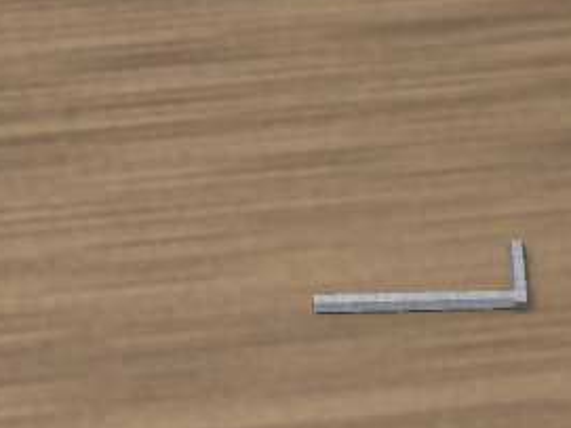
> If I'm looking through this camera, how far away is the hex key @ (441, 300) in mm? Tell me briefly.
Depth: 334 millimetres.
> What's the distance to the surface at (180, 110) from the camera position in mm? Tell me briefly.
385 millimetres or so.
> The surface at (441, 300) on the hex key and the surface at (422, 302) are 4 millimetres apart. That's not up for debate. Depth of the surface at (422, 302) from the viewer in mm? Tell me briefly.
Depth: 339 millimetres.
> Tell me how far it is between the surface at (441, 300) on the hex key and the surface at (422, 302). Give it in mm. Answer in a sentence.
You said it's 4 millimetres.
